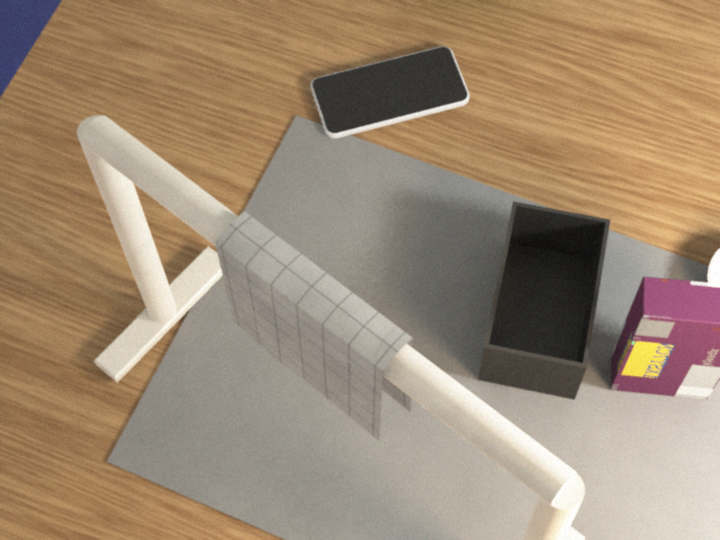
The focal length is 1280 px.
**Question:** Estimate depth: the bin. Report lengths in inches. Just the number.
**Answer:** 49

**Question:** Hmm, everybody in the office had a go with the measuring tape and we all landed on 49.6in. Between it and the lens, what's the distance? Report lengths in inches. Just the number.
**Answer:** 49.6

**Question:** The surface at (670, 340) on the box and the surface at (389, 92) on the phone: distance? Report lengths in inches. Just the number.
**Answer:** 17.1

